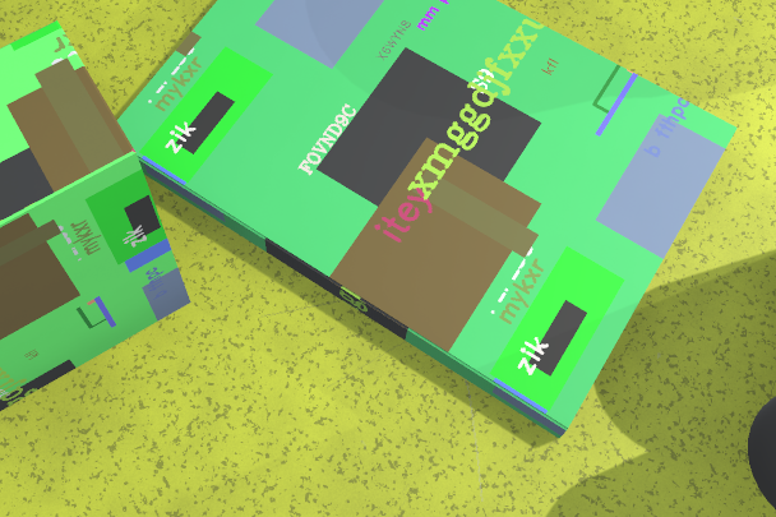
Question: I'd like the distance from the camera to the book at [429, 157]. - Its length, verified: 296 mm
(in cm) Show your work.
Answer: Actual size = 29.6 cm (given)
Edges: (195, 28), (649, 283)
Size in the image = √((649 - 195)² + (283 - 28)²) = 521 px
Focal length ≈ 1110 px
Depth = focal length × actual size / size in the image = 1110 × 29.6 / 521 = 63.1 cm
